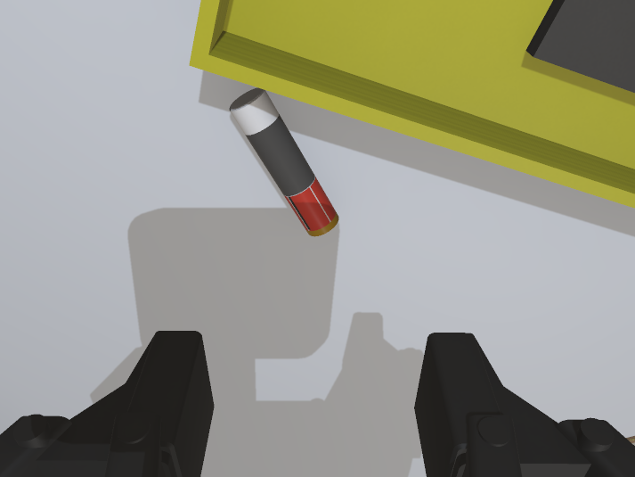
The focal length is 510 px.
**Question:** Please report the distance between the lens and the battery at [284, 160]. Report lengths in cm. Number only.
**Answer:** 13.5

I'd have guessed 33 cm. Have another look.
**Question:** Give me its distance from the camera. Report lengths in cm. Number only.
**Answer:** 13.5

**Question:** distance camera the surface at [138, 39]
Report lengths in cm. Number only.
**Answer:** 12.7

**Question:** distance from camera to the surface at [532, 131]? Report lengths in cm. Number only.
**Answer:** 13.7

